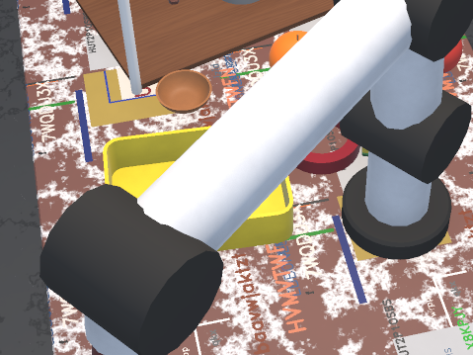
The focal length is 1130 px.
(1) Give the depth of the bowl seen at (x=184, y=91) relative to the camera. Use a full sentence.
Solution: The camera depth at the bowl seen at (x=184, y=91) is 162 cm.
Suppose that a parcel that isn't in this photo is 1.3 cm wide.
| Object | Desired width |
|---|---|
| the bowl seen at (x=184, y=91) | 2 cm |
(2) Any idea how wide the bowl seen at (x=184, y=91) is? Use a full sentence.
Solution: The physical width of the bowl seen at (x=184, y=91) comes out to 8 cm.
